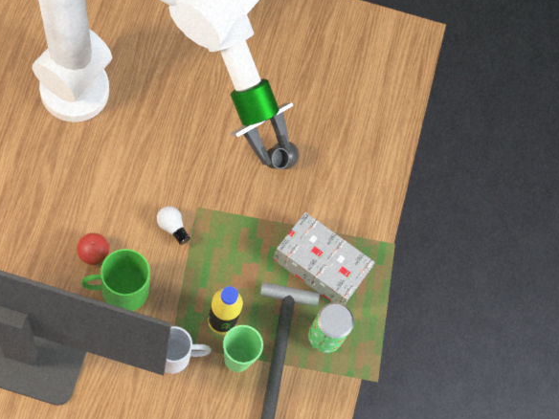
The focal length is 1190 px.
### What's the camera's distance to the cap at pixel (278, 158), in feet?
6.6

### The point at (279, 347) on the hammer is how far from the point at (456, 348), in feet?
3.6

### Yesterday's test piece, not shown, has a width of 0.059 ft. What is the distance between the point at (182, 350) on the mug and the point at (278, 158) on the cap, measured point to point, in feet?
1.4

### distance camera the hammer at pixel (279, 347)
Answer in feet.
7.2

